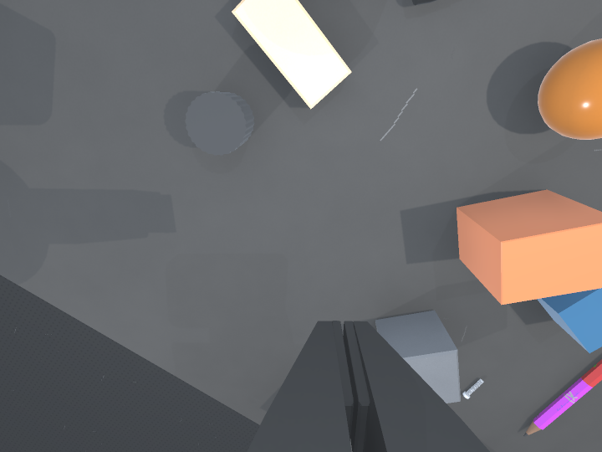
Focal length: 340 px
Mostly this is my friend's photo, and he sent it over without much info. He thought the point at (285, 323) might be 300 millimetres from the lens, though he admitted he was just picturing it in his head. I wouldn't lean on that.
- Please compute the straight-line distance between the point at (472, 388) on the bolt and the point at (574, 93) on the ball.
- Approximately 199 millimetres.
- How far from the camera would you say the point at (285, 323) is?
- Approximately 230 millimetres.
